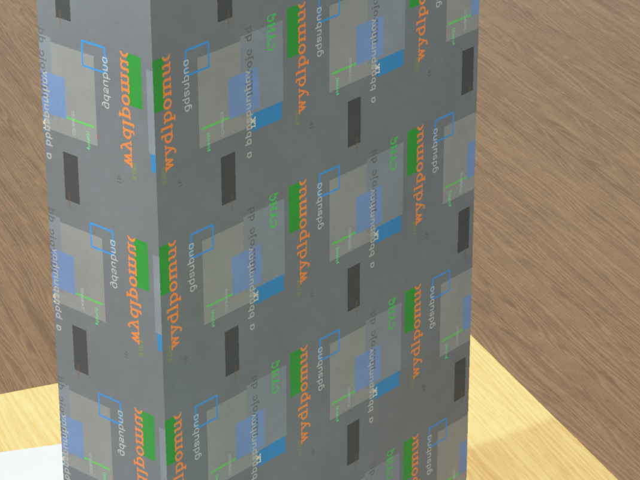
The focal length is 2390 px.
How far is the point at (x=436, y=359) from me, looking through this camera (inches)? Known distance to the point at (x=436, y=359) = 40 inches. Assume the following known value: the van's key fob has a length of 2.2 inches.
40
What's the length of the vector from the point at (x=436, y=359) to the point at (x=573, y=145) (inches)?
112.4
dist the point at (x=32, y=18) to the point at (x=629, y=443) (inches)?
70.9
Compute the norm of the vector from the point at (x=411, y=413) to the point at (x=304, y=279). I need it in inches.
4.4
